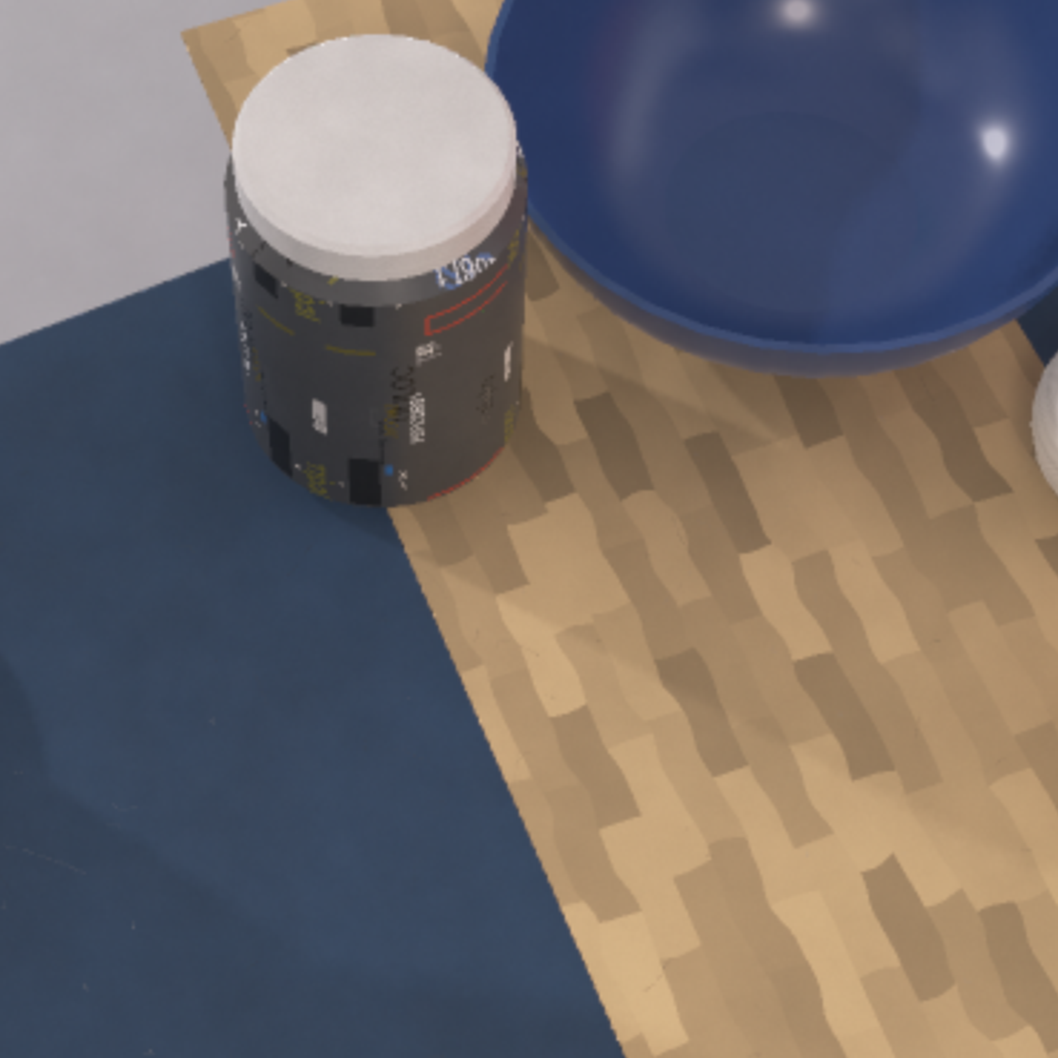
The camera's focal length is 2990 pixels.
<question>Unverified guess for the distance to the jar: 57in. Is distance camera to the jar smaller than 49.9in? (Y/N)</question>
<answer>Y</answer>
